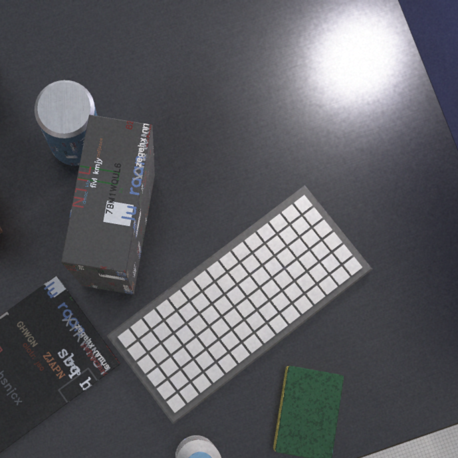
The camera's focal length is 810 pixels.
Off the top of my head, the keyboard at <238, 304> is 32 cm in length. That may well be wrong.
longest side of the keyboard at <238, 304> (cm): 29.9
